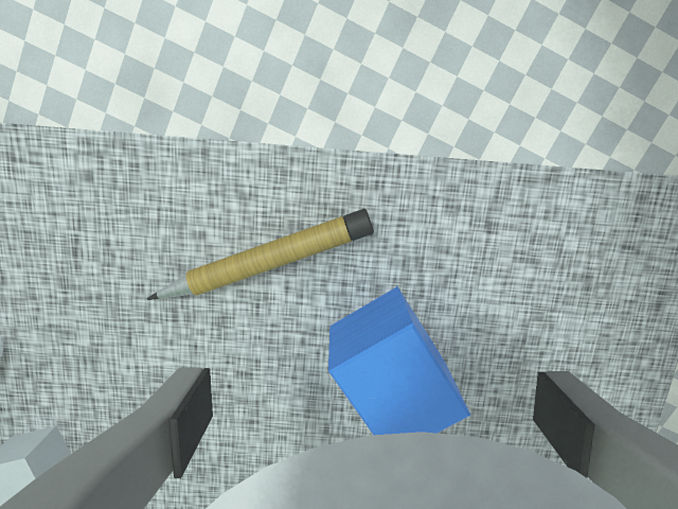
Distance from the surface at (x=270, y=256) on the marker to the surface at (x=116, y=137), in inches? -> 4.1 inches
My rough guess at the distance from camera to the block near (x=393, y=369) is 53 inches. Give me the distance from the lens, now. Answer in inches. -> 8.2 inches
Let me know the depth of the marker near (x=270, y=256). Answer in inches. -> 9.3 inches
